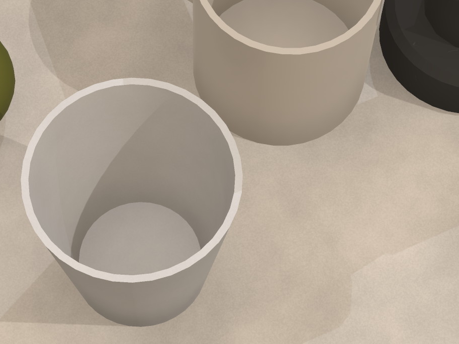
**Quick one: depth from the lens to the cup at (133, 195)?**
~71.7 centimetres.

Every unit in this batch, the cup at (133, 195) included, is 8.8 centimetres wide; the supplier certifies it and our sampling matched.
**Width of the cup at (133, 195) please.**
8.8 centimetres.

